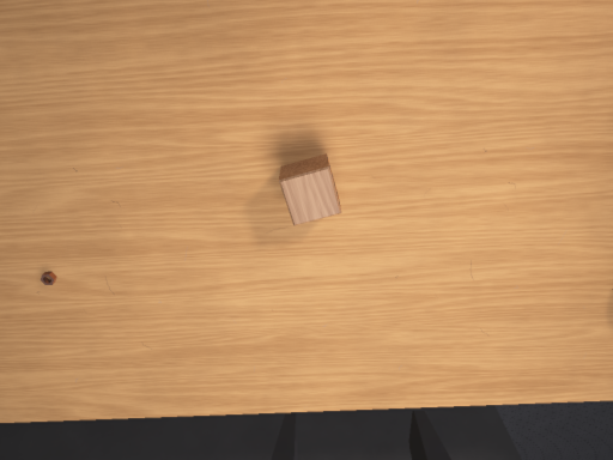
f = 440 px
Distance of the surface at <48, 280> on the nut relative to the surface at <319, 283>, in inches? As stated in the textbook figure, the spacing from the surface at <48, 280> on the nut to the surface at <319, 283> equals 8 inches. 8 inches.
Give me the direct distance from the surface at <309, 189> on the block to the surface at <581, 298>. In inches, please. 9.3 inches.
